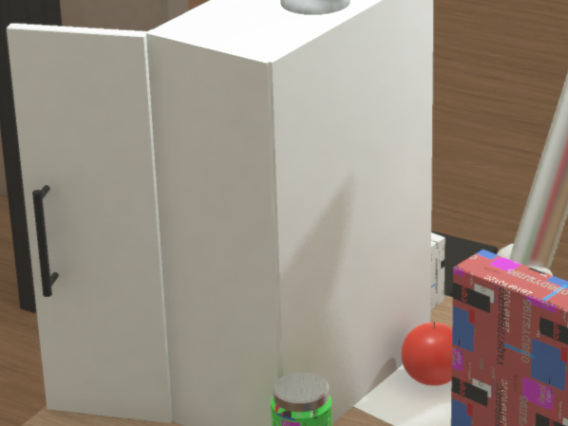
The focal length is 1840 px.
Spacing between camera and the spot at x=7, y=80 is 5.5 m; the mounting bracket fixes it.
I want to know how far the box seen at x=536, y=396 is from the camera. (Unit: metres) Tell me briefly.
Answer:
The z-distance from the camera to the box seen at x=536, y=396 is 2.66 m.
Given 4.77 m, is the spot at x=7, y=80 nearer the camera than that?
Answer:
nope
